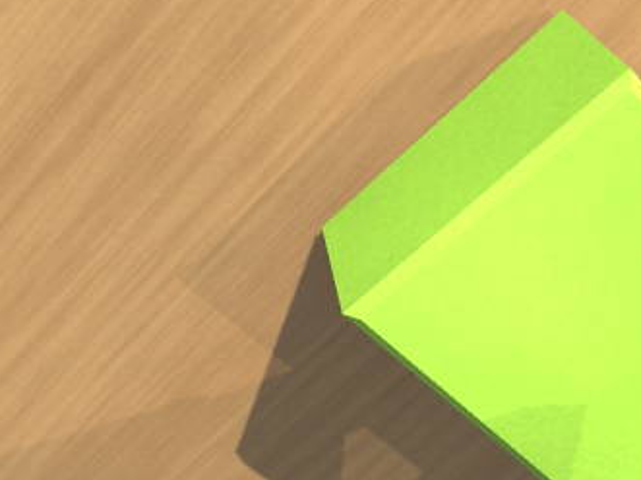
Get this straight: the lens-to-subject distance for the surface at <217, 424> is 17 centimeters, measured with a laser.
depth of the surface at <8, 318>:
15.6 centimeters
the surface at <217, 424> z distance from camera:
17 centimeters
